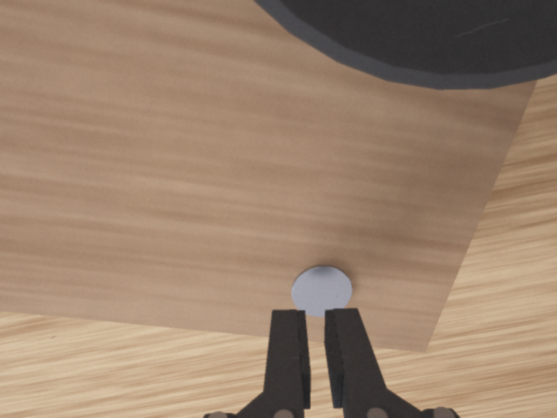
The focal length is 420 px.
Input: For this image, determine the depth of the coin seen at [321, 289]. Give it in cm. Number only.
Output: 15.6
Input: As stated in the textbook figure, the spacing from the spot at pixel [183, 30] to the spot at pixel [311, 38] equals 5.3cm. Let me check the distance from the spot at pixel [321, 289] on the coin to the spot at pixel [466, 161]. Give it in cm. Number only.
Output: 6.7
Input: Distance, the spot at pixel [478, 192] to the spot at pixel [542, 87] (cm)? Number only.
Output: 3.7
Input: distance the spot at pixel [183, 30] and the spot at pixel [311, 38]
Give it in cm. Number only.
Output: 5.3
